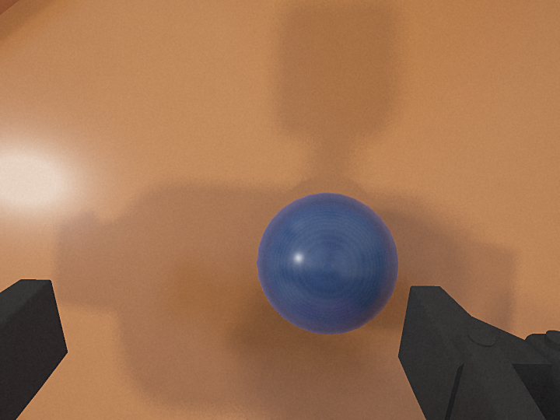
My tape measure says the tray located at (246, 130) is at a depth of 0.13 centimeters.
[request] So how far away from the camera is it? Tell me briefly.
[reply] I think there's been a mix-up: it looks like 14 centimeters, not 0.13 centimeters.
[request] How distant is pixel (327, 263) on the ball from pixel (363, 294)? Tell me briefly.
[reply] Looks like 1.3 centimeters.
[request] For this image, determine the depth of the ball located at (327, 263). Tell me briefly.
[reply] Approximately 9.1 centimeters.
